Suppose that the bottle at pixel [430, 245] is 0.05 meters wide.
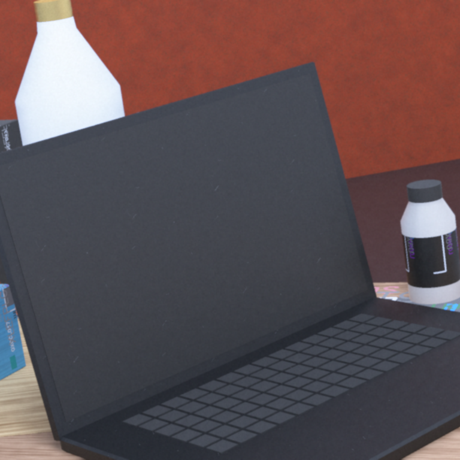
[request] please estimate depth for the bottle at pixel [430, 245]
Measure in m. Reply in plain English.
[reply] The depth of the bottle at pixel [430, 245] is 1.4 meters.
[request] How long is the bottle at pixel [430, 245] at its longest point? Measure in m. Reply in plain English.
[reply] The true length of the bottle at pixel [430, 245], not its pixel size, is 0.12 meters.
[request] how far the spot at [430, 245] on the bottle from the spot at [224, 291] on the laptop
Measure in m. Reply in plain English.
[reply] The distance from the spot at [430, 245] on the bottle to the spot at [224, 291] on the laptop is 0.22 meters.
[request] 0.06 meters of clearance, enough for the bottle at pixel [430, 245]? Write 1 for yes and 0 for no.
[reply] 1
